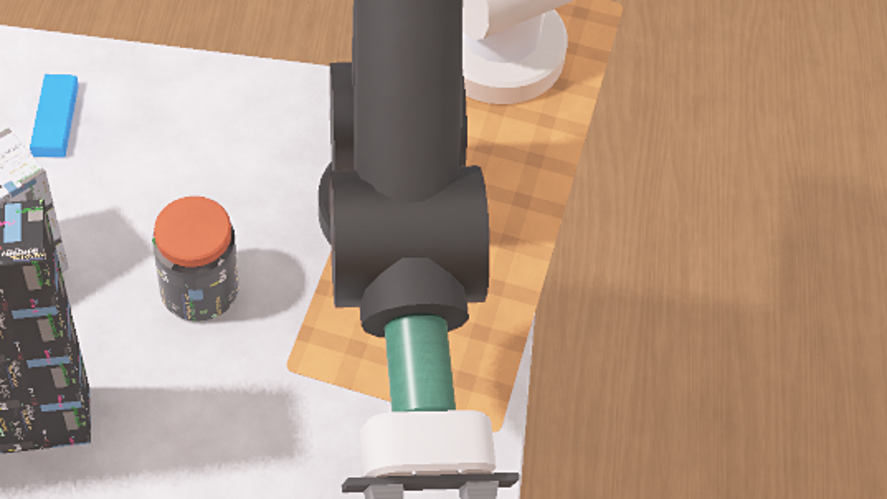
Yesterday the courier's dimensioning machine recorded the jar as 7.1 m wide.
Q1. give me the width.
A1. That 7.1 m doesn't fit this picture. I'd estimate 0.07 m.

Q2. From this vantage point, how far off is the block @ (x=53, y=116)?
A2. Approx. 1.55 m

